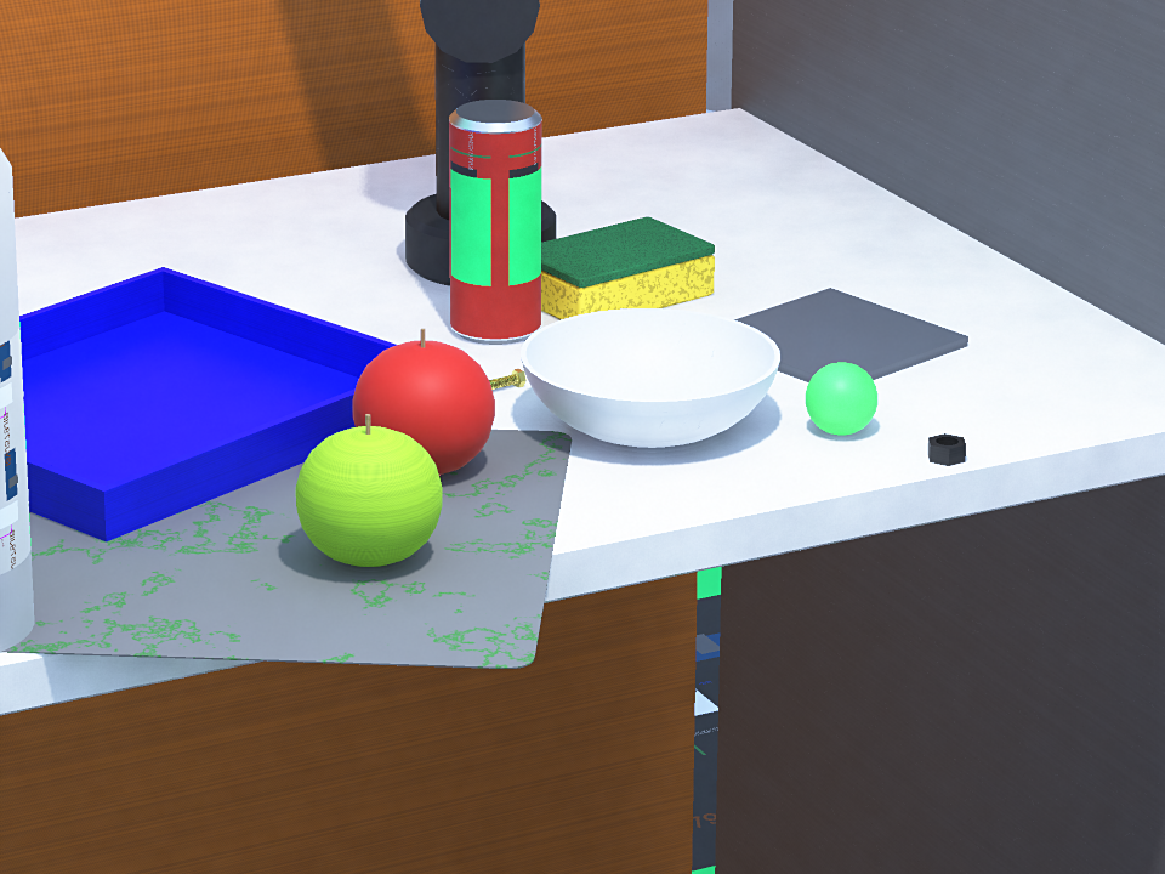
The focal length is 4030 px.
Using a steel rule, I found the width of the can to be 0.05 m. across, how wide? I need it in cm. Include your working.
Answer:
Real span ≈ 5.0 cm, as given
So the width is 5.0 cm.
